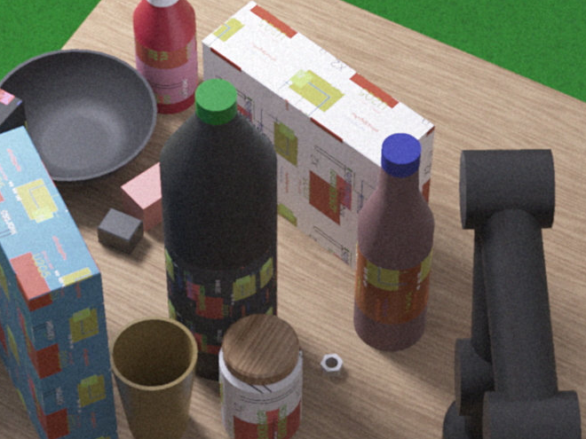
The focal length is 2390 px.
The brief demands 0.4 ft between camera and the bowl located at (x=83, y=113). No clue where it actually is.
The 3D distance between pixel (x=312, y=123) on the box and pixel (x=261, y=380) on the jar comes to 0.7 ft.
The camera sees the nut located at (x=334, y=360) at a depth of 6.4 ft.
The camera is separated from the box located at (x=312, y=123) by 6.2 ft.
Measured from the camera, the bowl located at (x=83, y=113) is 6.9 ft away.
